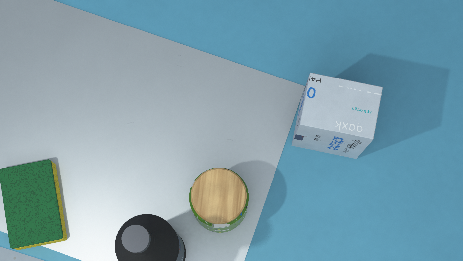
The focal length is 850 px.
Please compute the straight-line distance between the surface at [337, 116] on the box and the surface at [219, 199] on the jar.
18.7 centimetres
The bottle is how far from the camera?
91 centimetres
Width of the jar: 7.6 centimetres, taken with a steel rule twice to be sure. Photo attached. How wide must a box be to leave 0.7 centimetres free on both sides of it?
9 centimetres
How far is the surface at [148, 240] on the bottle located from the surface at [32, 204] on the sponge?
32.9 centimetres
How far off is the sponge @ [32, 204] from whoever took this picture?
117.1 centimetres
